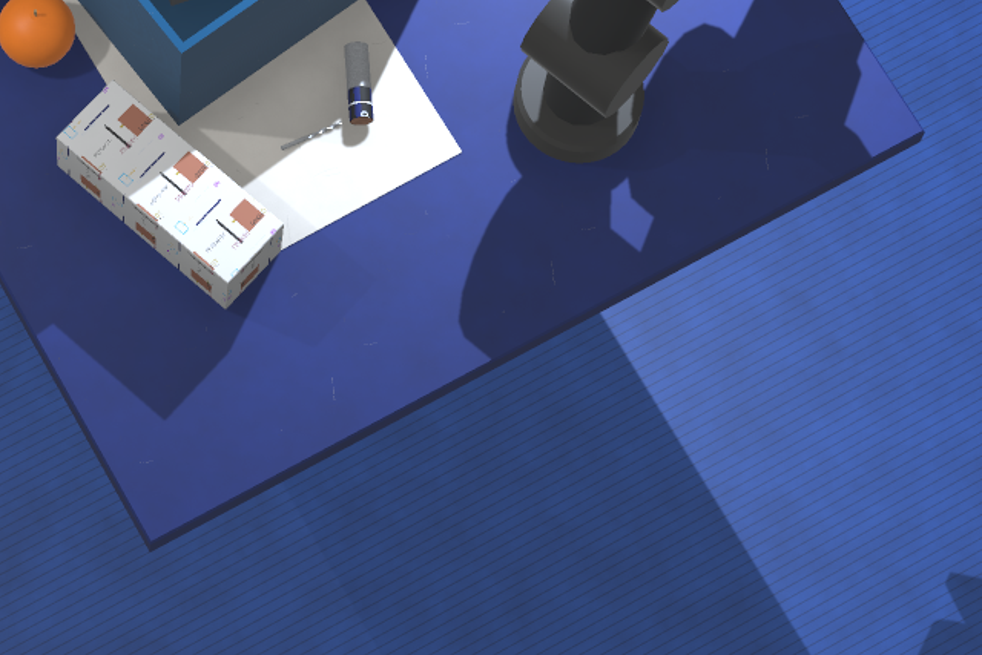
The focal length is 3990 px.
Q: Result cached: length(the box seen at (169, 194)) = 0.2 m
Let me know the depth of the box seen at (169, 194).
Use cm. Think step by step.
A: Real size ≈ 20.0 cm, as given
Edges: (78, 115), (259, 271)
Size in pixels = √((259 - 78)² + (271 - 115)²) = 239 px
Distance from the camera = focal length · real size / size in pixels = 3990 · 20.0 / 239 = 333.9 cm
